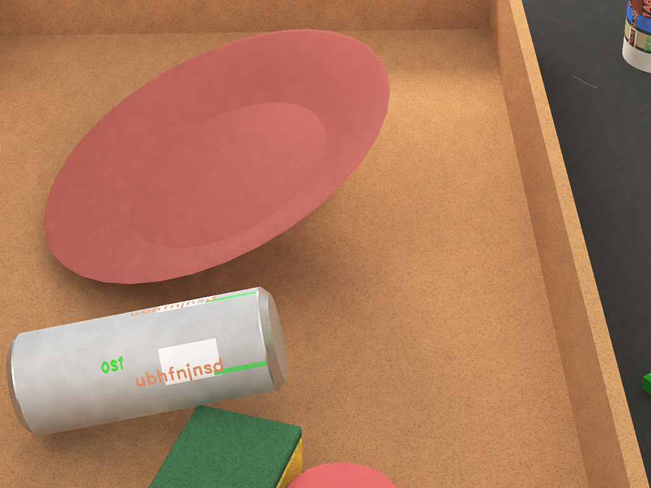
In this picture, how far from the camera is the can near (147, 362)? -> The can near (147, 362) is at a depth of 741 mm.
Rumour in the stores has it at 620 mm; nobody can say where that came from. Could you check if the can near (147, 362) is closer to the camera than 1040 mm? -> Yes.
